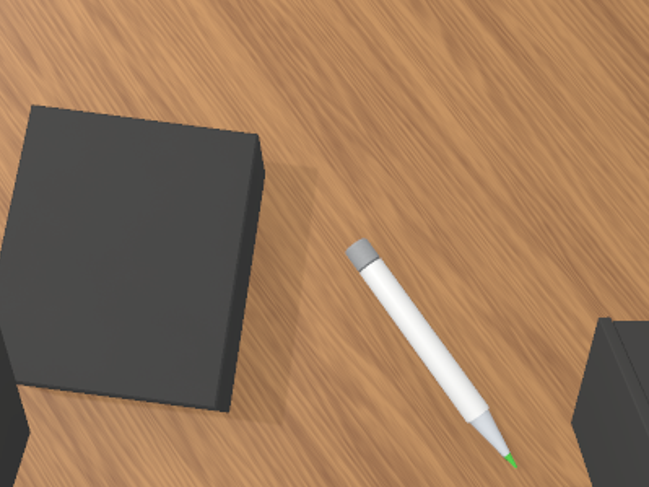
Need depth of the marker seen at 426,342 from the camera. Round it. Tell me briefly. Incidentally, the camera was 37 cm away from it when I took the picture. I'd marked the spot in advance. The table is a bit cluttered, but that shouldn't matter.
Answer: The depth is 37 cm.
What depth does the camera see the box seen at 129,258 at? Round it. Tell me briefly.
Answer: It's 33 cm away.
